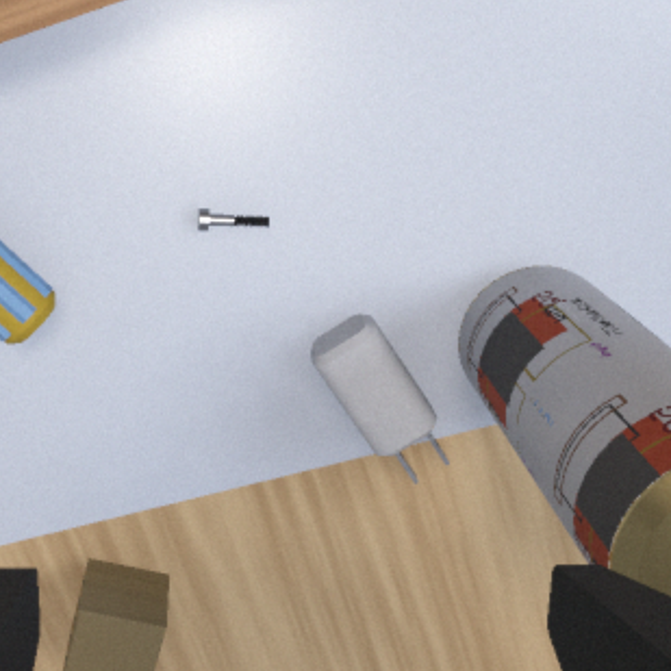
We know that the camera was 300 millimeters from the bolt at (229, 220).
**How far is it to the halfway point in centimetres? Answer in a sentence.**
That would be 15 cm.

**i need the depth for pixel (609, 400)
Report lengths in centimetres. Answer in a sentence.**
The camera is 23.7 cm from pixel (609, 400).

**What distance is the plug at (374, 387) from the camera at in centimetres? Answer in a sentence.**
That's 31.3 cm.

